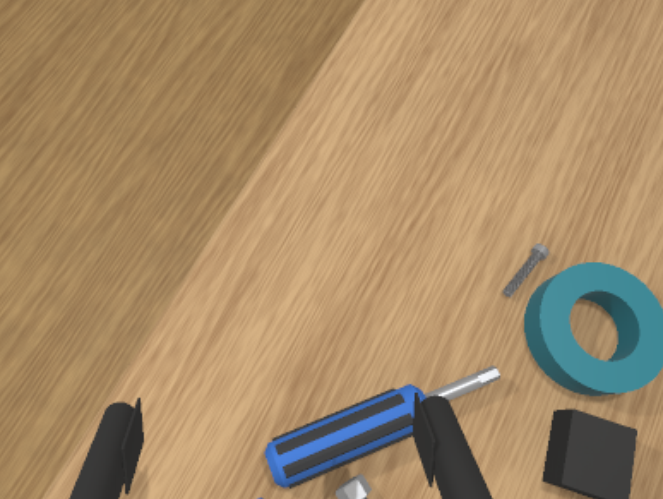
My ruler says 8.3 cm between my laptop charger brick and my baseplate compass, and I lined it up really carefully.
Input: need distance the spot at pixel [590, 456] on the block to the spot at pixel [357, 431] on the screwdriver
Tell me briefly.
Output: Roughly 9.9 cm.
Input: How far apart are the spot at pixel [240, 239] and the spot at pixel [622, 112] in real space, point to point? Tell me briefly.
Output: About 22.1 cm.
